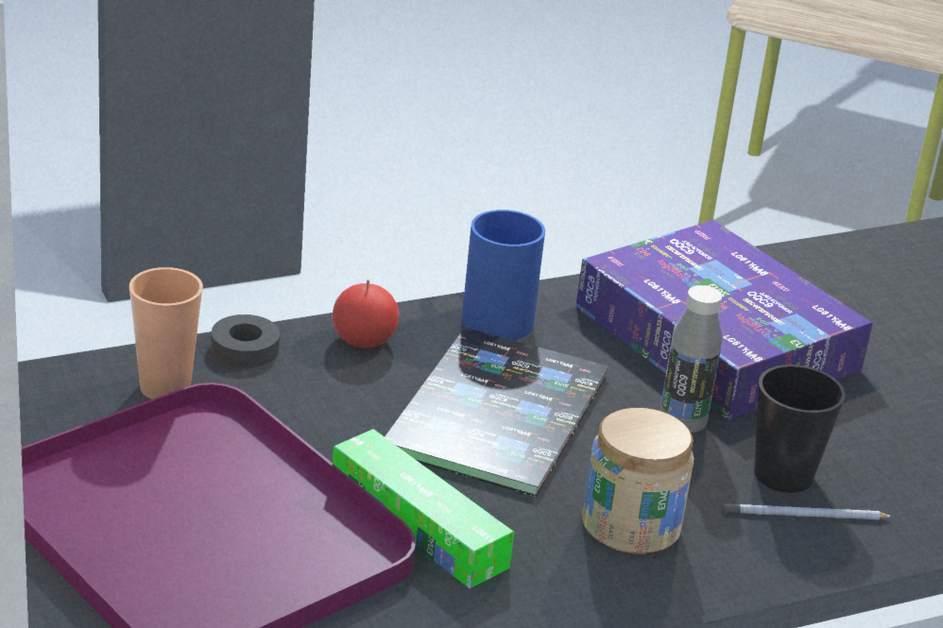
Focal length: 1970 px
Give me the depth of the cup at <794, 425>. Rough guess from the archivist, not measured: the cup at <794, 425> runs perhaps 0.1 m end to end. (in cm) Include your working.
Physical size ≈ 11.2 cm
Endpoints: (764, 485), (809, 368)
Size in the image = √((809 − 764)² + (485 − 368)²) = 125 px
Distance = focal length × physical size / size in the image = 1970 × 11.2 / 125 = 176.5 cm
